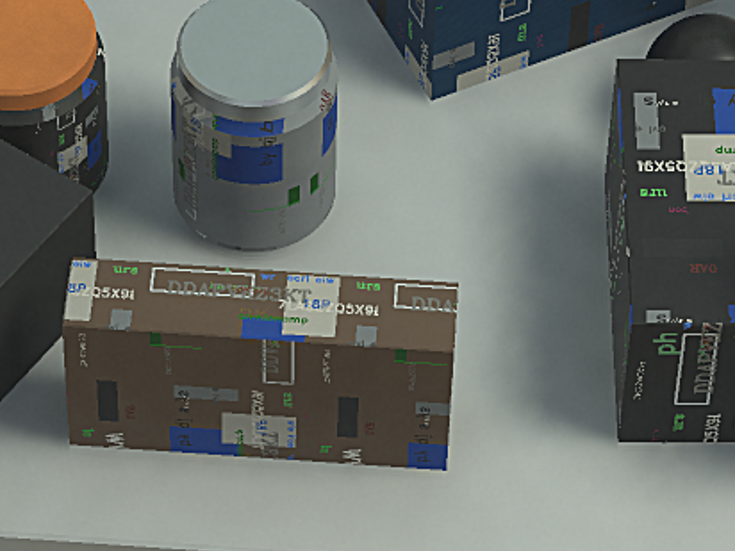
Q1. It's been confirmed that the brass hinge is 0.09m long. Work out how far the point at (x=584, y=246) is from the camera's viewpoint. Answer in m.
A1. 2.02m

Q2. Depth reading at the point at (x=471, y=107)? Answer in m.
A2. 2.07m

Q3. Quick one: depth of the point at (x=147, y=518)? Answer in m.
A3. 1.91m

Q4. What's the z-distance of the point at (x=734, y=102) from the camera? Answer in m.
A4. 1.95m

